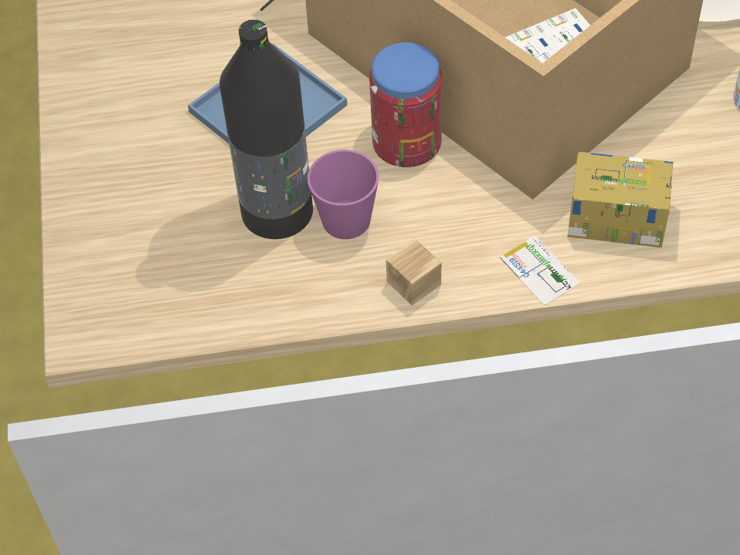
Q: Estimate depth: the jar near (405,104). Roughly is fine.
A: 1.8 metres
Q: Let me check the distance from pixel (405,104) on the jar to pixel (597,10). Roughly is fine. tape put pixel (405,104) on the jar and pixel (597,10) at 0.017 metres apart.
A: 0.017 metres can't be right. It looks like about 0.4 metres.
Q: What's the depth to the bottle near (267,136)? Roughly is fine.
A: 1.7 metres
